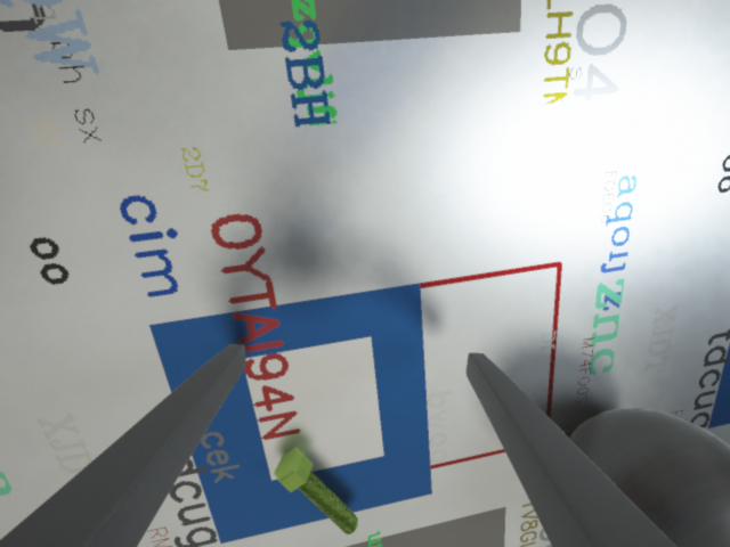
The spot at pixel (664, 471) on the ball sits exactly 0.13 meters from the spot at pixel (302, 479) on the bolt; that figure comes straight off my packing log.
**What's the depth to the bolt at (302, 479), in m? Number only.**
0.13

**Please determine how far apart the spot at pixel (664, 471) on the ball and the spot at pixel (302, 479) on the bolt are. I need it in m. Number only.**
0.13

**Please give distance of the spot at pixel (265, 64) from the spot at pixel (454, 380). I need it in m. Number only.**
0.14

